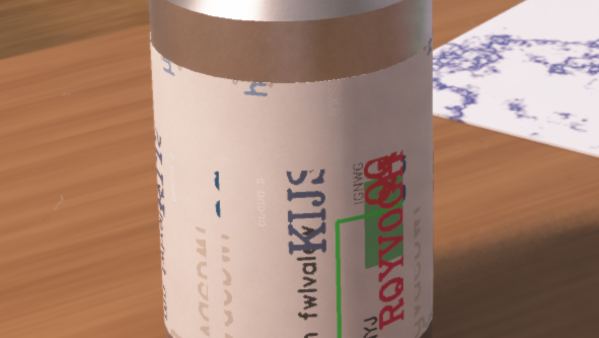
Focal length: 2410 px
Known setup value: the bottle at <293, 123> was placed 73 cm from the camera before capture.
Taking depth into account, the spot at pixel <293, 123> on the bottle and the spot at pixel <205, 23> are 4 cm apart.
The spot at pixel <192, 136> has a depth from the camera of 74.6 cm.
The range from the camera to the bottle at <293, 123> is 73 cm.
